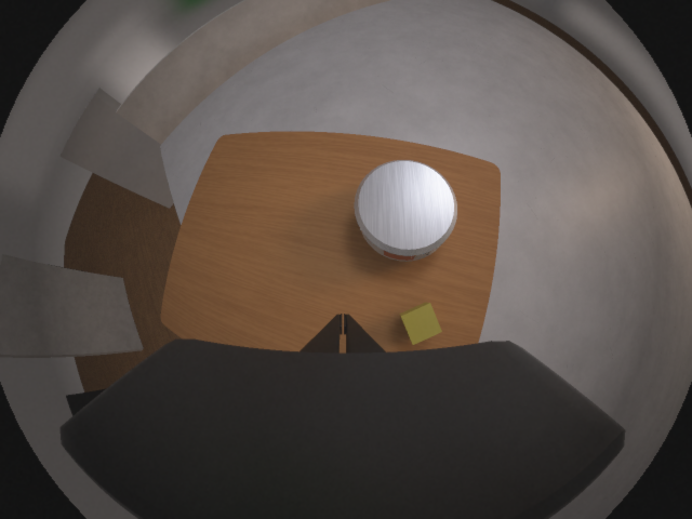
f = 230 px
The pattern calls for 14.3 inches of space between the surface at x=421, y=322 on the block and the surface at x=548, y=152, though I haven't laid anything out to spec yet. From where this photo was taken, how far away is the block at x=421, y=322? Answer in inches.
Maybe 6.4 inches.
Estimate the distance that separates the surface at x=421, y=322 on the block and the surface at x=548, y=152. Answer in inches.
Estimated: 10.7 inches.
